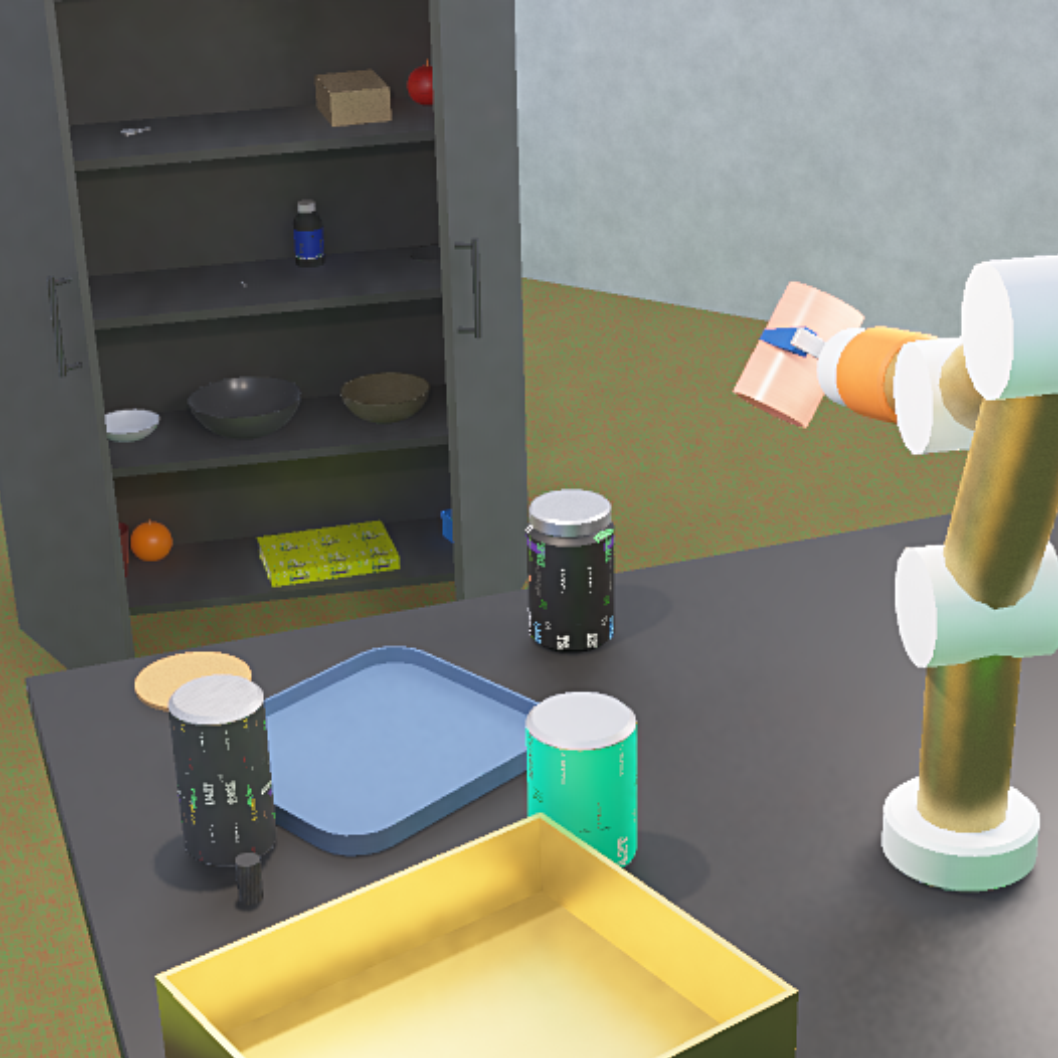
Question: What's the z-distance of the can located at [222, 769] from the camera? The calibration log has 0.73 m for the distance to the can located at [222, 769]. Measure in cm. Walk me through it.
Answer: Distance ≈ 73.0 cm (given)
There's nothing to calculate: the depth is 73.0 cm.
